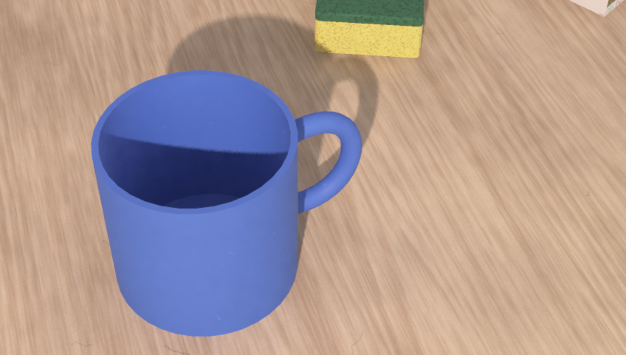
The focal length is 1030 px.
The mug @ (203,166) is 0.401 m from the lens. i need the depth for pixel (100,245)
0.398 m
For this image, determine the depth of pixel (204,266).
0.341 m
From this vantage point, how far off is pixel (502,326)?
0.373 m
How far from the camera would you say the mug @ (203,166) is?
0.401 m
